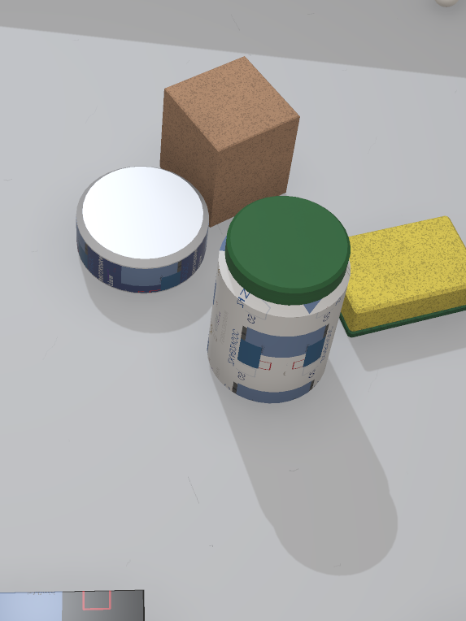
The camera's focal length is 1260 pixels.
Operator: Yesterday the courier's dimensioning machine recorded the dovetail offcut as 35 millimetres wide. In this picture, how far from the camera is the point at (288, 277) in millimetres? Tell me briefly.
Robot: Maybe 680 millimetres.
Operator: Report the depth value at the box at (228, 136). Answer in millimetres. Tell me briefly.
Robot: It's about 792 millimetres away.
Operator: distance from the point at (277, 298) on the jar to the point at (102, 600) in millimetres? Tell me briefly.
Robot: It comes to 184 millimetres.
